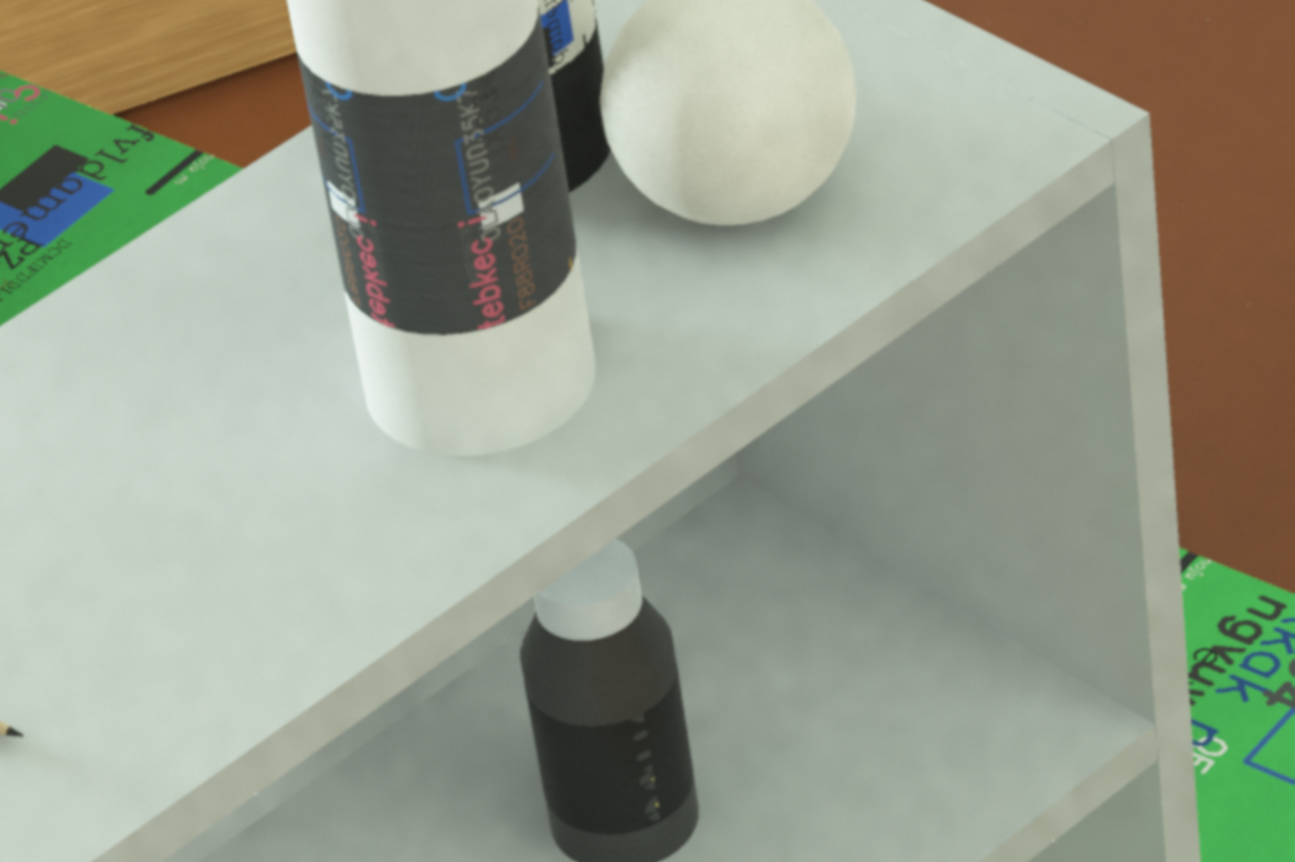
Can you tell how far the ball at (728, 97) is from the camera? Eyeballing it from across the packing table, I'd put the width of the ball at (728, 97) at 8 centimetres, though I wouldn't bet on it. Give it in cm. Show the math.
Real size ≈ 6.5 cm
Edge pixels: (637, 187), (817, 8)
Size in the image = √((817 − 637)² + (187 − 8)²) = 254 px
Focal length ≈ 5280 px
Depth = focal length × real size ÷ size in the image = 5280 × 6.5 ÷ 254 = 135.1 cm
